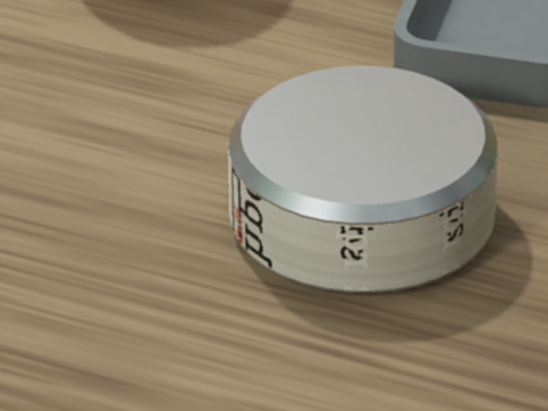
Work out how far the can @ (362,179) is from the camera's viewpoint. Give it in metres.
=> The distance from the camera to the can @ (362,179) is 1.176 m.
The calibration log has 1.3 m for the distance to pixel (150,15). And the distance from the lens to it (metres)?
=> The distance from the camera to pixel (150,15) is 1.3 m.
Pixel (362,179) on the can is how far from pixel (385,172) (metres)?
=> A string stretched from pixel (362,179) on the can to pixel (385,172) would measure 0.008 m.
